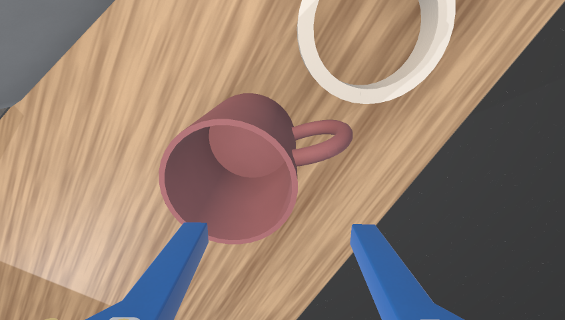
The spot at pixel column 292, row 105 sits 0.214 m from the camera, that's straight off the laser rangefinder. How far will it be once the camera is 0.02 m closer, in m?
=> 0.194 m
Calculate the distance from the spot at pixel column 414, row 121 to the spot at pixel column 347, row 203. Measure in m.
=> Around 0.088 m
